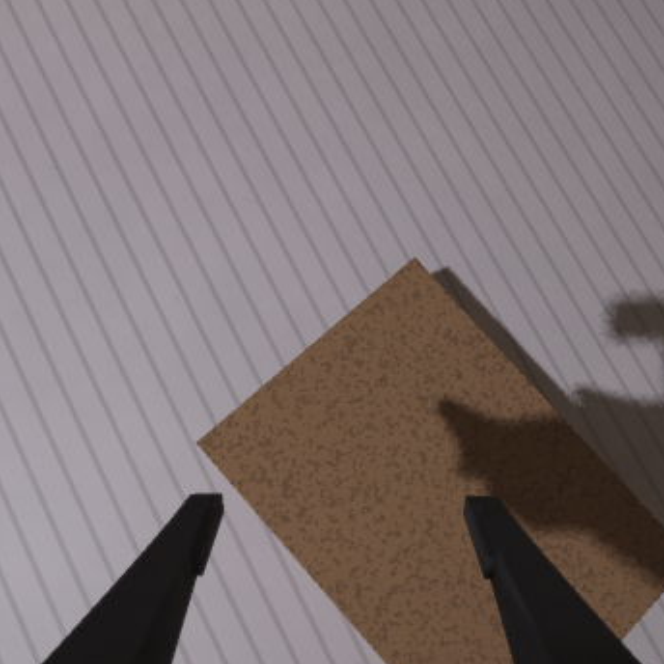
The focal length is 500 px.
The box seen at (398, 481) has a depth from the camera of 288 millimeters.
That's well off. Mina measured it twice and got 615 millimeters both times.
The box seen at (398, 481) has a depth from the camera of 615 millimeters.
